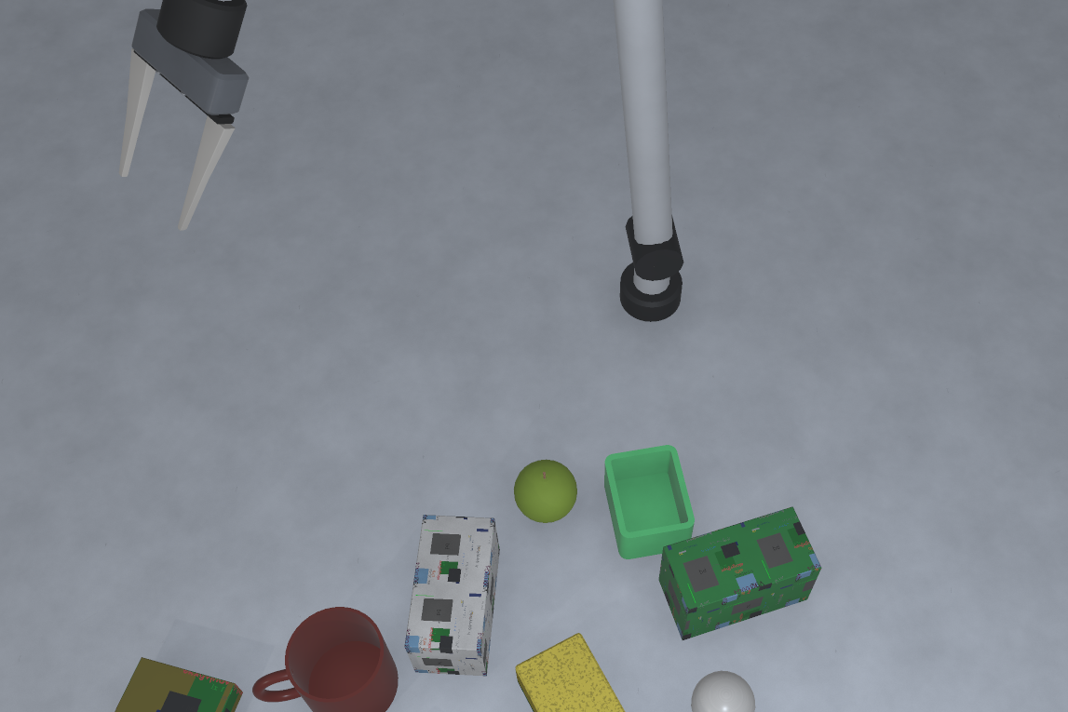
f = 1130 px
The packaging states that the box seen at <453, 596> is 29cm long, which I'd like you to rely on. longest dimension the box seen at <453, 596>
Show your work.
Real span ~ 29.0 cm (your figure)
So the length is 29.0 cm.
